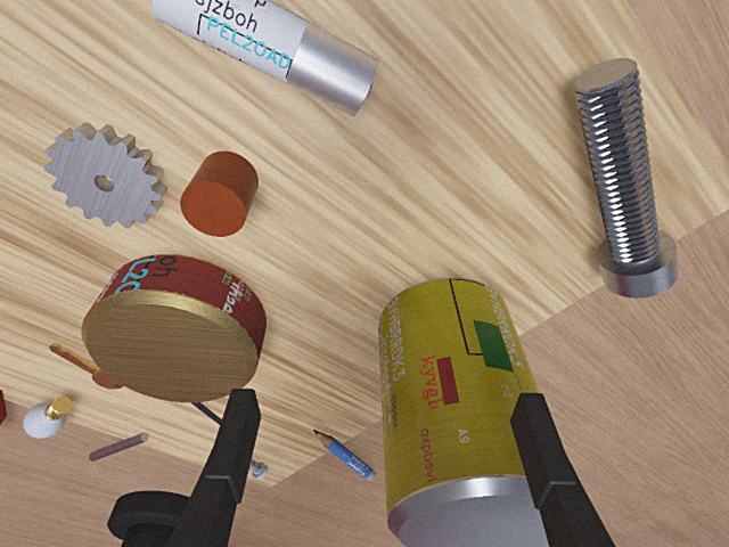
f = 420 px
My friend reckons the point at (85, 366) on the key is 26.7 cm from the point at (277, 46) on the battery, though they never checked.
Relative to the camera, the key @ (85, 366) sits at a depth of 26.5 cm.
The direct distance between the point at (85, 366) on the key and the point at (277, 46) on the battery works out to 23.7 cm.
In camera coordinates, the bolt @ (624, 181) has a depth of 16.2 cm.
